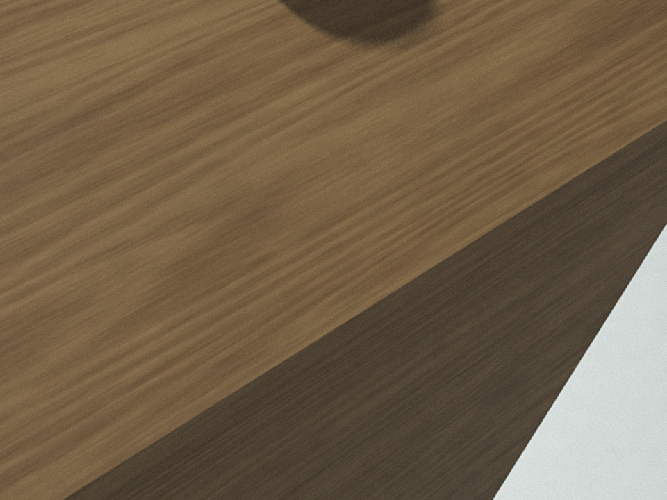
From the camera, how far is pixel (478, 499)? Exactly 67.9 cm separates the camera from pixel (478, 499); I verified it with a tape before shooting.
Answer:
67.9 cm
